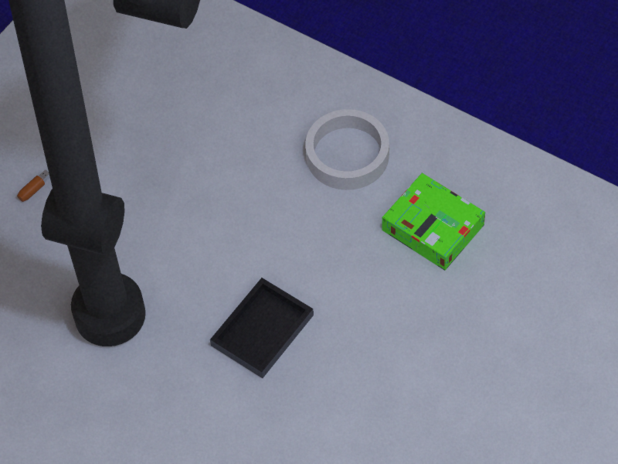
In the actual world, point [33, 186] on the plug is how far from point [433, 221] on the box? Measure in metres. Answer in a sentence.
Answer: The Euclidean distance from point [33, 186] on the plug to point [433, 221] on the box measures 0.45 meters.
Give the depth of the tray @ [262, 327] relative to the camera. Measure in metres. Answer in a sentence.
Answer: The distance between the lens and the tray @ [262, 327] is 1.78 meters.
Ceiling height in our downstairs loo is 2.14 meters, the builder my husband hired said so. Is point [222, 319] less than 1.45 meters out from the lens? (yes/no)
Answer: no
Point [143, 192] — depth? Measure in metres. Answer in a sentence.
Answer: The distance from the camera to point [143, 192] is 1.88 meters.
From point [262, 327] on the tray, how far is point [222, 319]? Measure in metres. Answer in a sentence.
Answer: The 3D distance between point [262, 327] on the tray and point [222, 319] comes to 0.05 meters.
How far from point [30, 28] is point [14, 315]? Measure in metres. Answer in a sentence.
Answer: Going straight from point [14, 315] to point [30, 28] covers 0.5 meters.
